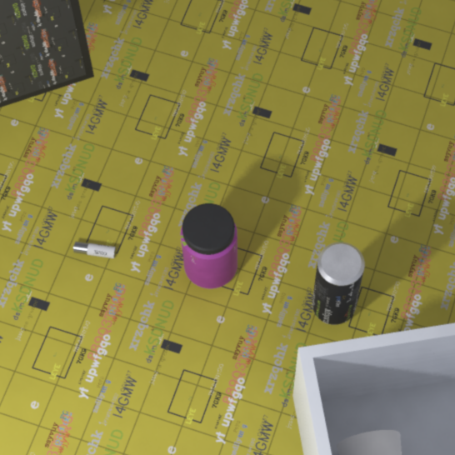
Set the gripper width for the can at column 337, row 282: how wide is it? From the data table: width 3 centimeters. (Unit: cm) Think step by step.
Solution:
Physical size ≈ 3.0 cm, as given
So the width is 3.0 cm.
